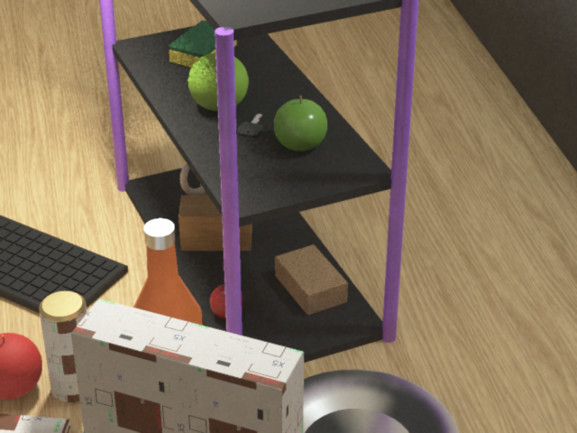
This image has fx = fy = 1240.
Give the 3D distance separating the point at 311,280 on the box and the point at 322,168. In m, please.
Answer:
0.2 m
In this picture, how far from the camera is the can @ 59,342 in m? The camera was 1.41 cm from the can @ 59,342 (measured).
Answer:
Roughly 1.41 m. The 1.41 cm figure must have the wrong number or unit.
